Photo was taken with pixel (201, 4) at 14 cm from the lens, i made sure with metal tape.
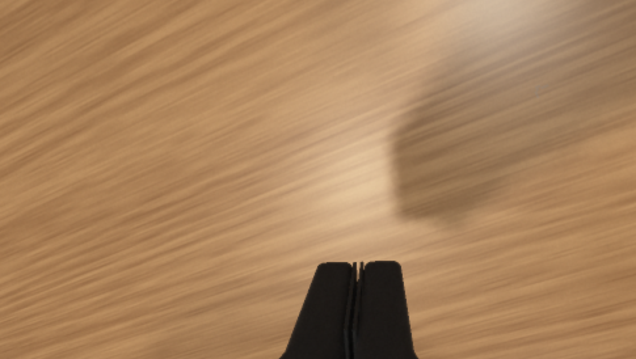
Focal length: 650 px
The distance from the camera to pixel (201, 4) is 14 cm.
